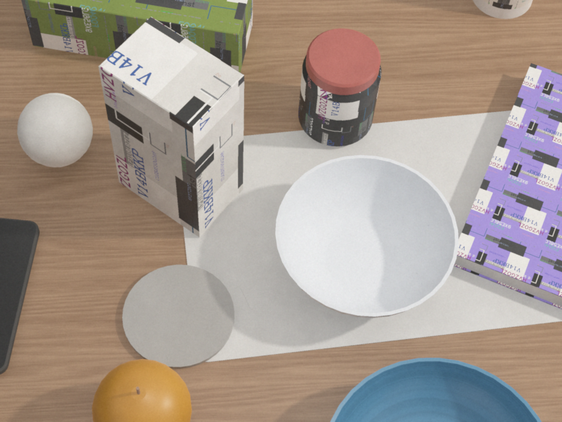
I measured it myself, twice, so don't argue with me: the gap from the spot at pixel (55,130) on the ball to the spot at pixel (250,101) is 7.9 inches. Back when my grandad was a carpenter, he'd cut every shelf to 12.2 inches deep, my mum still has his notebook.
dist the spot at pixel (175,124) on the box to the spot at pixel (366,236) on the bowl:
9.1 inches
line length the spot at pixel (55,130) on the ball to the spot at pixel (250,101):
7.9 inches
